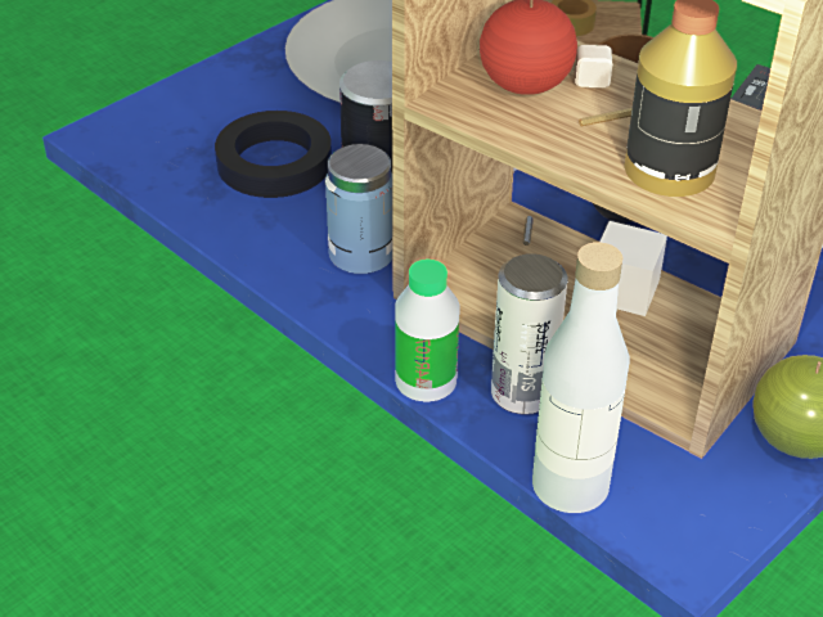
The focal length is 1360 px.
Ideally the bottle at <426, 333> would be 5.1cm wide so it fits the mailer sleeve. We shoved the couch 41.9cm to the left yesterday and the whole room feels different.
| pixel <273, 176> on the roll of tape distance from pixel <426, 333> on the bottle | 31.5cm |
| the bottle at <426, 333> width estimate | 5cm |
